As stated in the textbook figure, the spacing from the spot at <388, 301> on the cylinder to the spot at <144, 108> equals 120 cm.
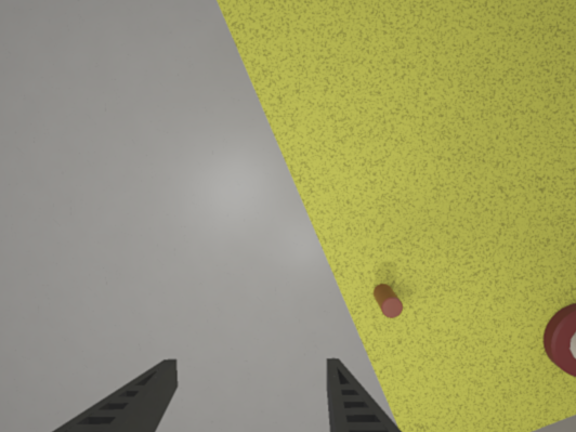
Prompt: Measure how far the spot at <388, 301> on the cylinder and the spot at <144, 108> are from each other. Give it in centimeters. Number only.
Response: 120

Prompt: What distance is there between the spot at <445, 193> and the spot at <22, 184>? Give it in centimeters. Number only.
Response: 145.5

